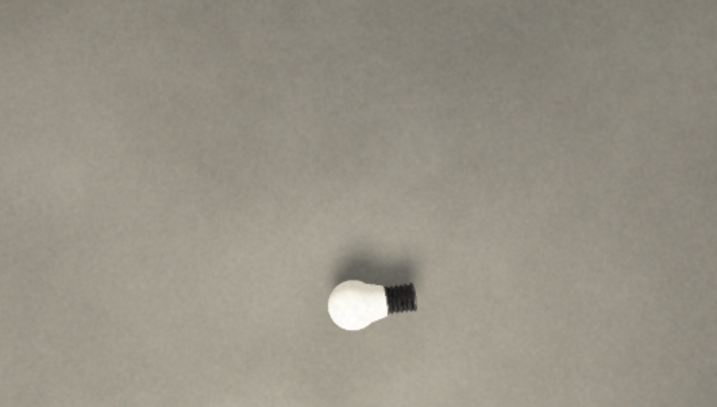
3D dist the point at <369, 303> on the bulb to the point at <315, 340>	3.7 cm
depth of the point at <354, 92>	28.2 cm
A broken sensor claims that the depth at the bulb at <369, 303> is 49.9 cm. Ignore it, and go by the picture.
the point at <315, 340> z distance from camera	26.6 cm
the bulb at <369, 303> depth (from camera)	25 cm
